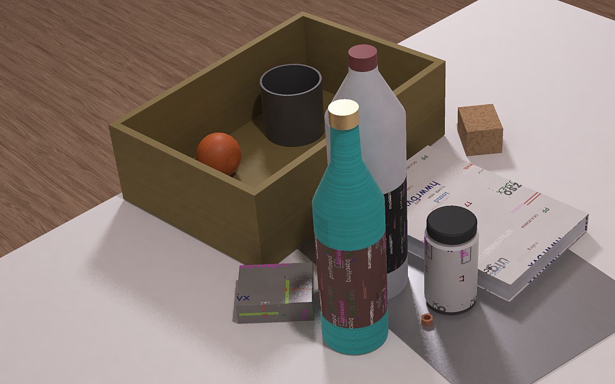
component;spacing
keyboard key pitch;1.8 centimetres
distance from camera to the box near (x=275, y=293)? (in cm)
127.8 centimetres.
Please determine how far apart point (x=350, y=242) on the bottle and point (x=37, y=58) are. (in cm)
224.3 centimetres.
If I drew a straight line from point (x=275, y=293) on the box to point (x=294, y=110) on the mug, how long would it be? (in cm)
33.9 centimetres.
